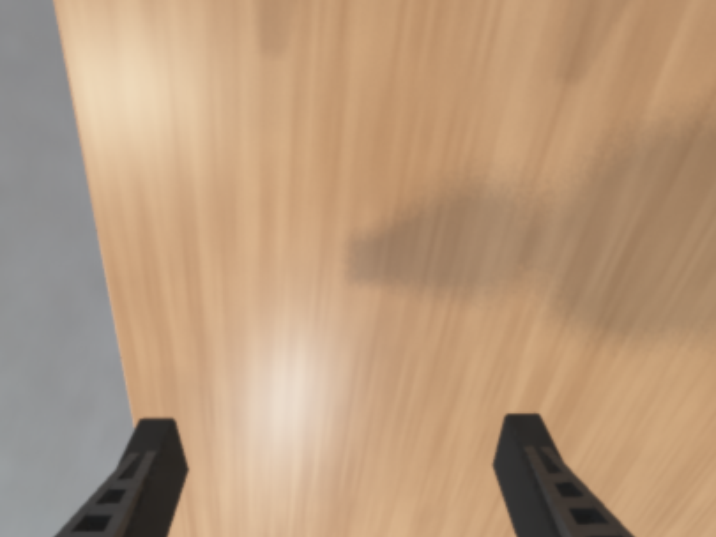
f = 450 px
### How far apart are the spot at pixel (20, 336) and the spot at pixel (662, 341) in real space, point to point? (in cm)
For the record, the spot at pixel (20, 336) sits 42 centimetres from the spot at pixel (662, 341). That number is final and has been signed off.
42 centimeters

